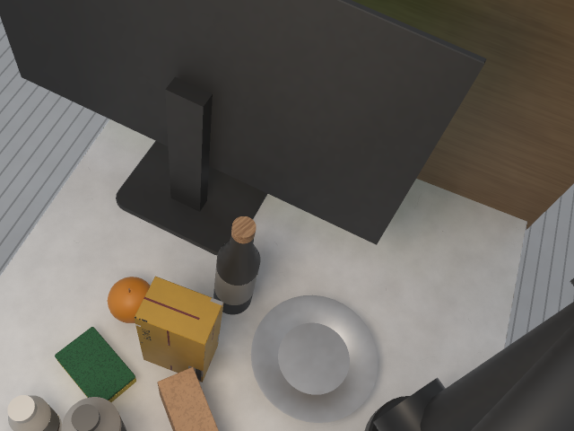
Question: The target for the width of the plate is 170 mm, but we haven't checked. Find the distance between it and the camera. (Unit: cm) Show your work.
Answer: Physical size ≈ 19.3 cm
Endpoints: (251, 359), (378, 359)
Apparent size = 378 - 251 = 127 px
Focal length ≈ 600 px
Distance = focal length × physical size / apparent size = 600 × 19.3 / 127 = 91.2 cm
